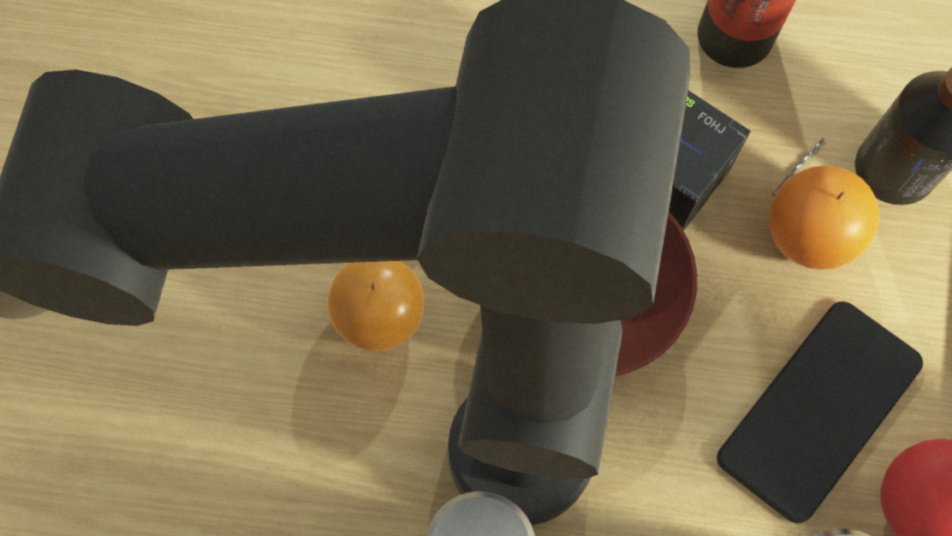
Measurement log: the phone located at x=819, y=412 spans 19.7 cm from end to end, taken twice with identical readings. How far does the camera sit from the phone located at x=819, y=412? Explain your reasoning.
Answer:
Actual size = 19.7 cm (your figure)
Endpoints: (756, 495), (882, 326)
Apparent size = sqrt((882 - 756)**2 + (495 - 326)**2) = 211 px
Focal length ~ 1190 px
Depth = focal length * actual size / apparent size = 1190 * 19.7 / 211 = 111.1 cm
